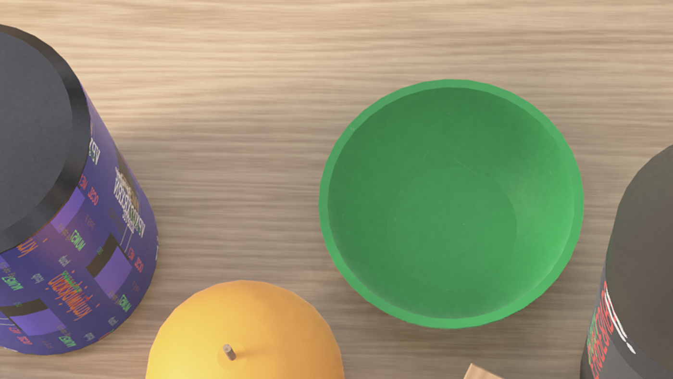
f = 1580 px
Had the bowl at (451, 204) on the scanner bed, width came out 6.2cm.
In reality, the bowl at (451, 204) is 6.2cm wide.
